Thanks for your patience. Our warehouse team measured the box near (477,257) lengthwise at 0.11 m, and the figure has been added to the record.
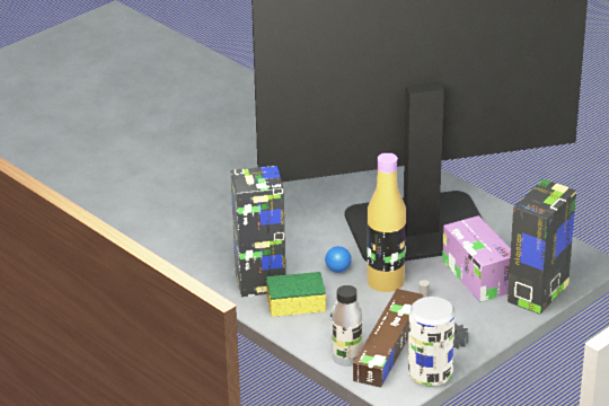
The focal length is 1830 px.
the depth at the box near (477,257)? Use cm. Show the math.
True size ≈ 11.0 cm (from the question)
Edge pixels: (449, 225), (508, 290)
Size in the image = √((508 − 449)² + (290 − 225)²) = 88 px
Depth = focal length × true size / size in the image = 1830 × 11.0 / 88 = 228.8 cm
